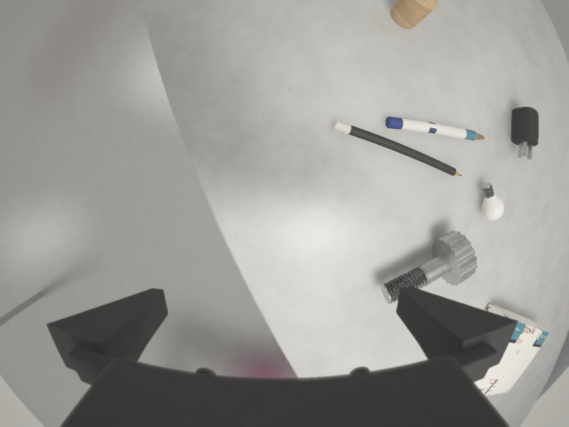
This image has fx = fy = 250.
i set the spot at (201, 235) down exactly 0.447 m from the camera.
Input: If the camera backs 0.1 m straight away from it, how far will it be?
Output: 0.547 m.
